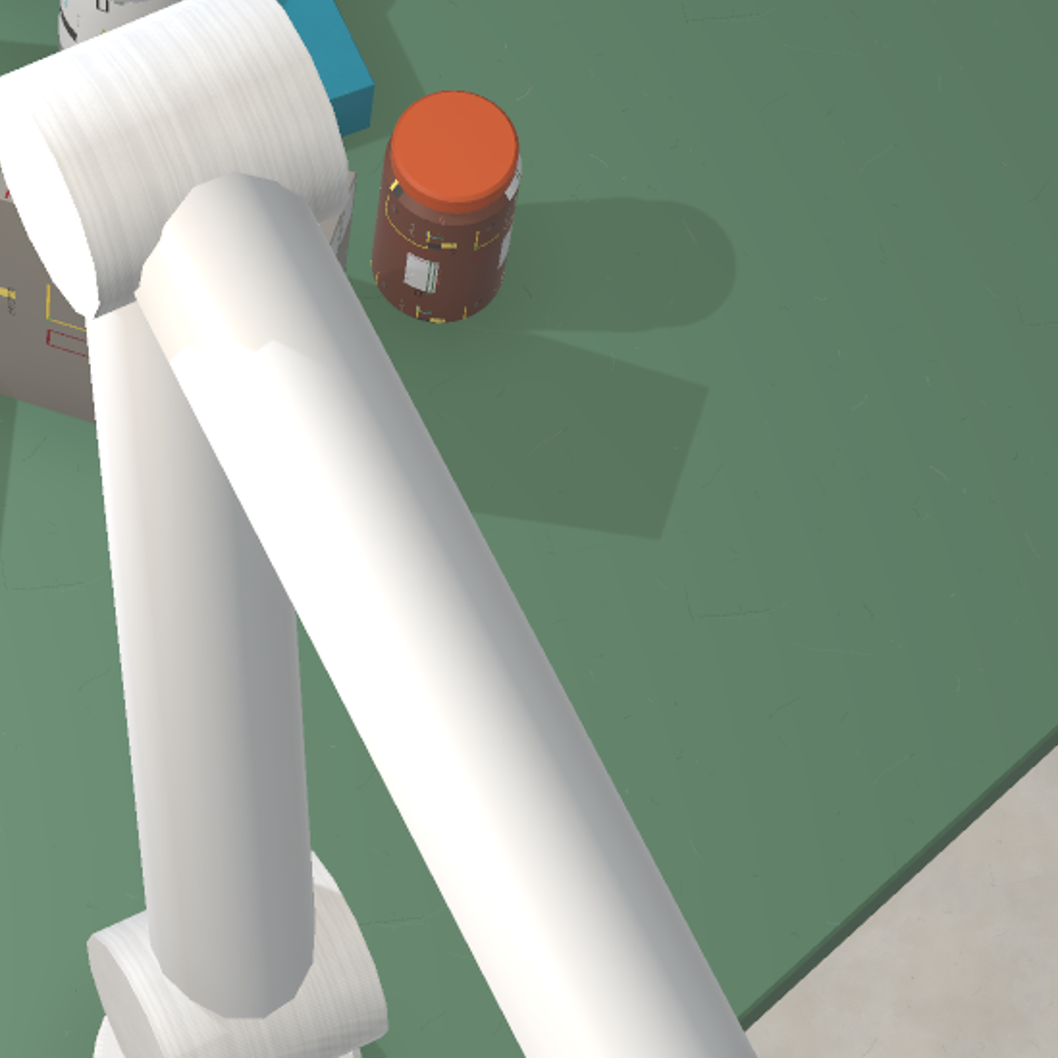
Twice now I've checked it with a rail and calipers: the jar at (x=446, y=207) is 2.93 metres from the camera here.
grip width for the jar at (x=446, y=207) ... 0.06 metres
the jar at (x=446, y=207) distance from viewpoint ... 2.93 metres
